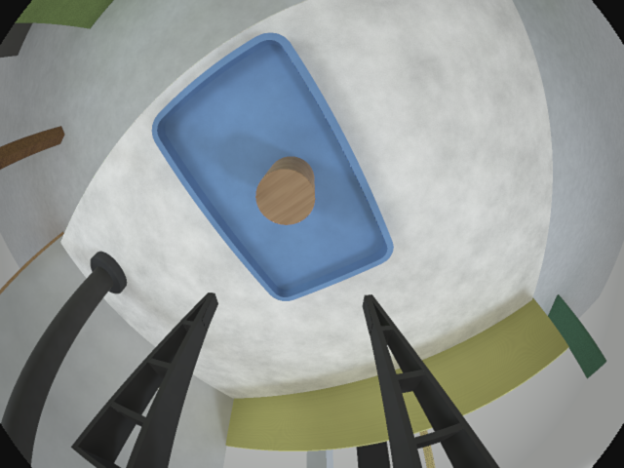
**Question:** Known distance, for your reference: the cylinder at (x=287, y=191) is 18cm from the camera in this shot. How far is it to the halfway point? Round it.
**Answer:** 9cm

